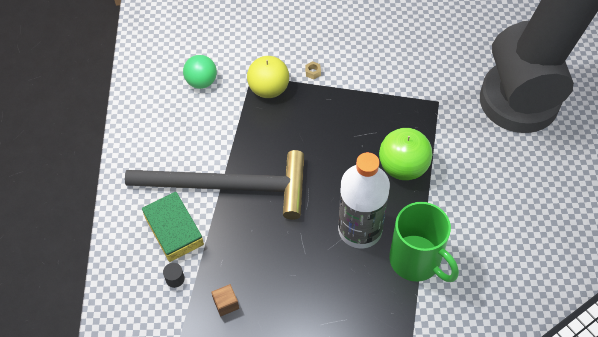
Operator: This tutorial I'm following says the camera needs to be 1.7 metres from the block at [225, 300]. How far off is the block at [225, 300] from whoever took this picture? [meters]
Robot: 1.117
